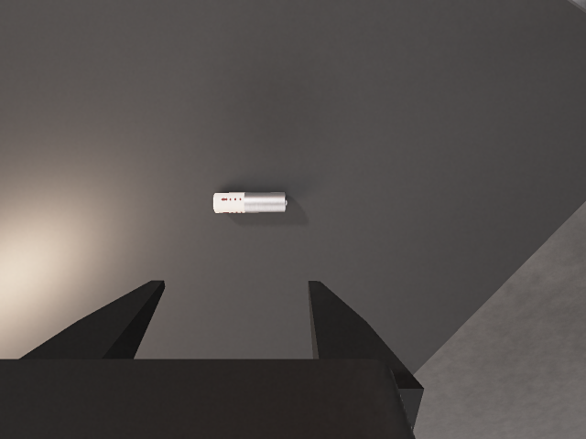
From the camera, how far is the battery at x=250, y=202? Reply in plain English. The depth is 0.226 m.
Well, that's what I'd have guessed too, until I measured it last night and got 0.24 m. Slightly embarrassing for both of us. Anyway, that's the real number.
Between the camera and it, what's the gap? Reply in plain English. 0.24 m from the camera.
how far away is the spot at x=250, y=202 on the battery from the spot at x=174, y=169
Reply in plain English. Straight line: 0.062 m.
